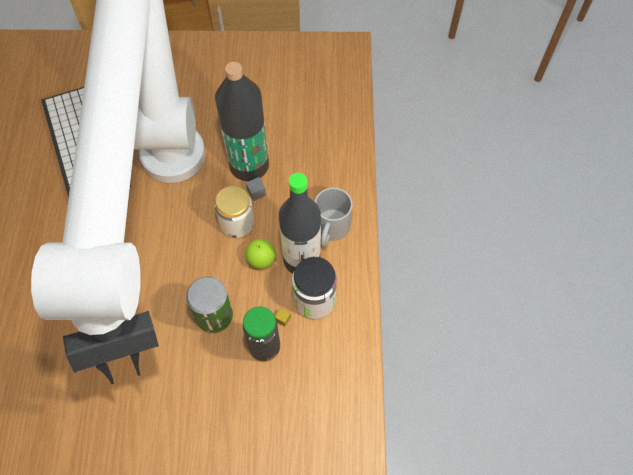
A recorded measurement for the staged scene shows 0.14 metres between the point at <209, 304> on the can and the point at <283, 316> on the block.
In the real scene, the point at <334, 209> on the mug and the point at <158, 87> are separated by 0.39 metres, point to point.
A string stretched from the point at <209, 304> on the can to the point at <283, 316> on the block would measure 0.14 metres.
